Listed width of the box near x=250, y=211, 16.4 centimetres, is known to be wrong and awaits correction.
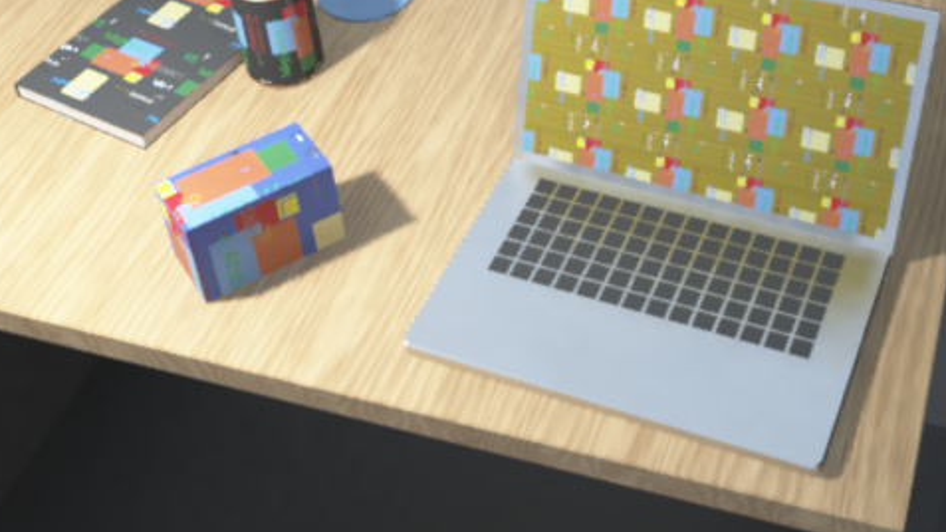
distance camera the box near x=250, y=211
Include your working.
Real size ≈ 13.7 cm
Edge pixels: (173, 246), (331, 172)
Size in pixels = √((331 - 173)² + (246 - 172)²) = 174 px
Focal length ≈ 1510 px
Distance = focal length × real size / size in pixels = 1510 × 13.7 / 174 = 118.9 cm
